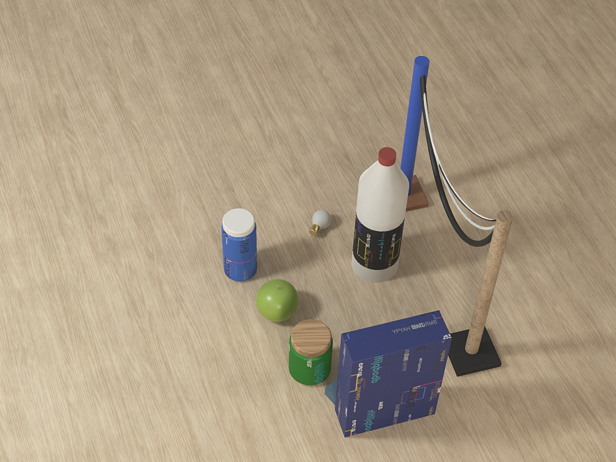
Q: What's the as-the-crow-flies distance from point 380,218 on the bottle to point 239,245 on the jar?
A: 0.8 ft
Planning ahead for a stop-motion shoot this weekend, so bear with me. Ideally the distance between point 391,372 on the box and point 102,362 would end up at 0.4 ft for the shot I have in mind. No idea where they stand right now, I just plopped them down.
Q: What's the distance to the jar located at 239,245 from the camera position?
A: 6.7 ft
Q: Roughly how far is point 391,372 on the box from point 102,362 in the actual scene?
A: 1.8 ft
